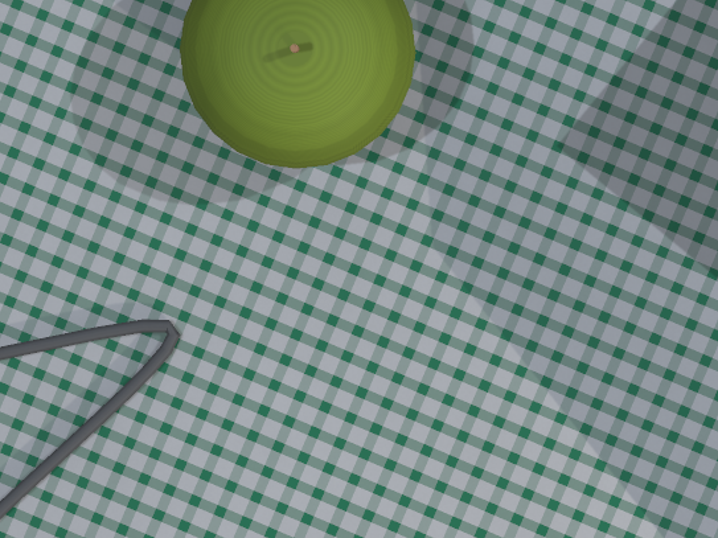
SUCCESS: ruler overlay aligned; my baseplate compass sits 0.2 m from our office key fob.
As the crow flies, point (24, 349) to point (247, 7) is 0.14 m.
